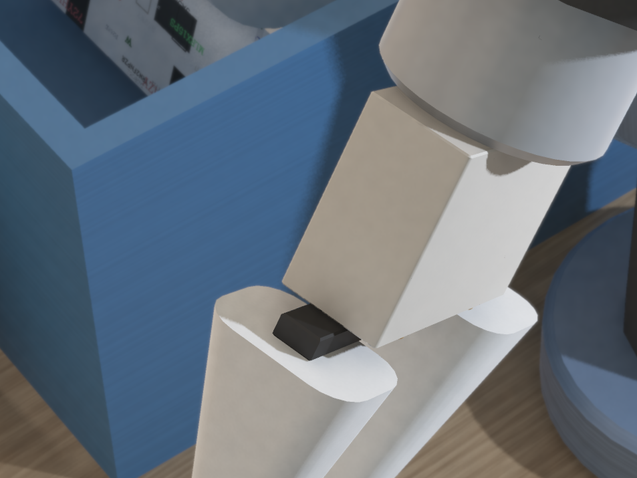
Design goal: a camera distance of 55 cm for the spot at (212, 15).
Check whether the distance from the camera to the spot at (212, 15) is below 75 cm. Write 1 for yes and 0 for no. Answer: 0
